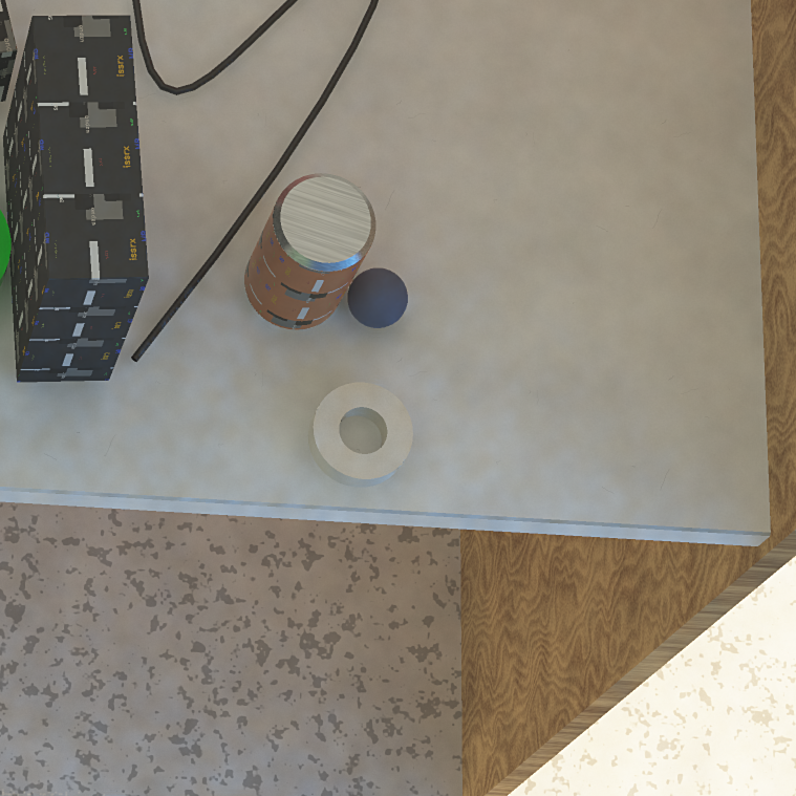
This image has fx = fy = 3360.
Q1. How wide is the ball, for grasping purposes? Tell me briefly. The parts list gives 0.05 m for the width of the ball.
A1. 0.05 m

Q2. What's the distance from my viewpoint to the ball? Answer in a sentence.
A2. The camera is 2.86 m from the ball.

